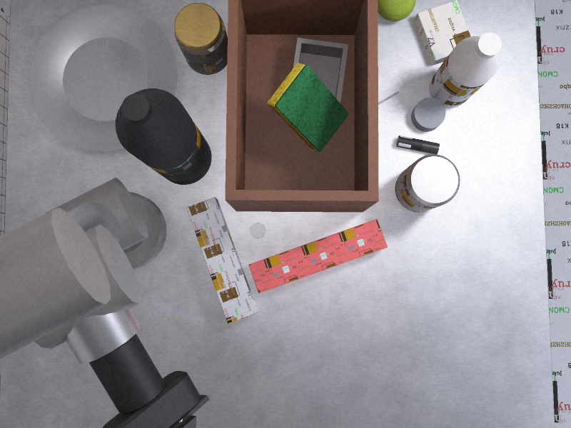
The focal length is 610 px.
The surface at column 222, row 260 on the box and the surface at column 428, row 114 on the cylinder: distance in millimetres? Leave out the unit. 390
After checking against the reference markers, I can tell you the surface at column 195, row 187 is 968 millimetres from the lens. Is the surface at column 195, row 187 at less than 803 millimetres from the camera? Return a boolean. False
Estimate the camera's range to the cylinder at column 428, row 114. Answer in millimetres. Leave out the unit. 950
